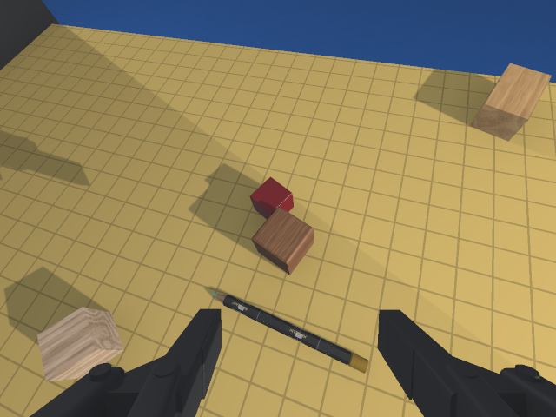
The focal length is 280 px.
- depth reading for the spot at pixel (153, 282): 25 centimetres.
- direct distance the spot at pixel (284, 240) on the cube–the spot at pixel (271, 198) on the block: 4.5 centimetres.
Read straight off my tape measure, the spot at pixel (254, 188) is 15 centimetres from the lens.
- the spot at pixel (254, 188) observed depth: 15 centimetres.
